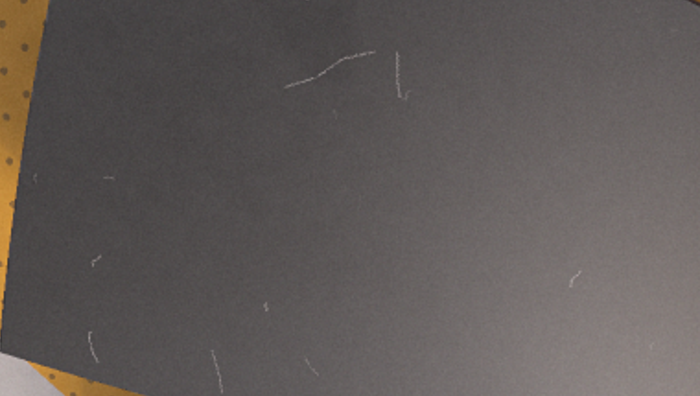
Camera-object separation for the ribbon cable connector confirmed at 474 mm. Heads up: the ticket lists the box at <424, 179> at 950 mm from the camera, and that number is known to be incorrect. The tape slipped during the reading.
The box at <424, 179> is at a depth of 149 mm.
